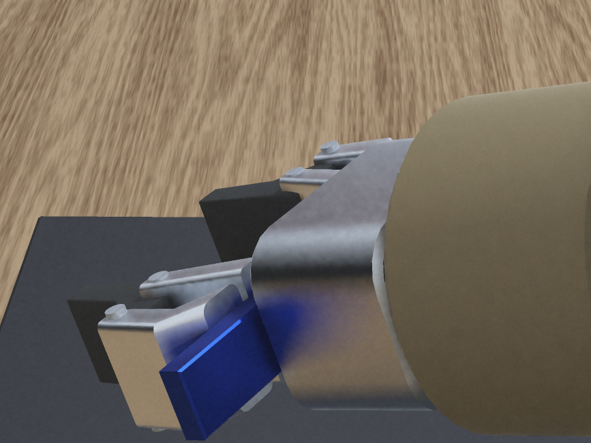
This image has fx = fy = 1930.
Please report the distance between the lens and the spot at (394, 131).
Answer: Roughly 2786 mm
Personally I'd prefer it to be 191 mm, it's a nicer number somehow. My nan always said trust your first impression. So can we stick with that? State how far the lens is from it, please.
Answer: Roughly 2786 mm
